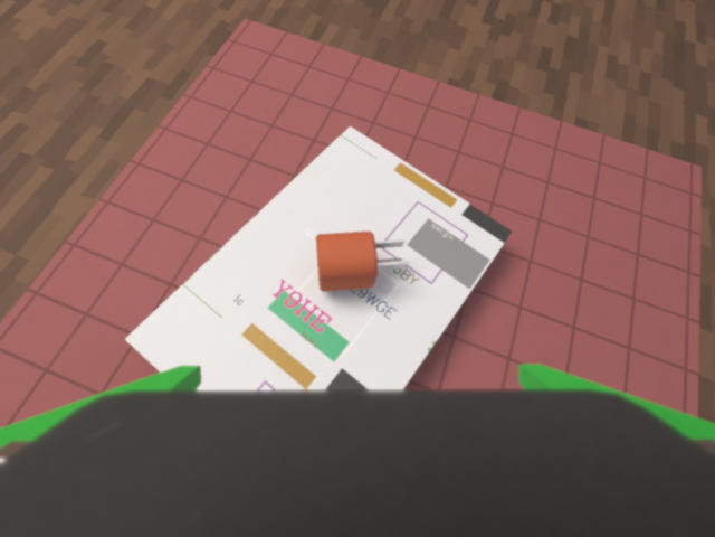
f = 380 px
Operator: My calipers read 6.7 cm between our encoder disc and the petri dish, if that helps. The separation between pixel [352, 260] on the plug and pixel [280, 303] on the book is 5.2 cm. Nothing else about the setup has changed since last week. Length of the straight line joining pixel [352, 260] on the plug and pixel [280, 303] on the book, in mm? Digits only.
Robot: 52
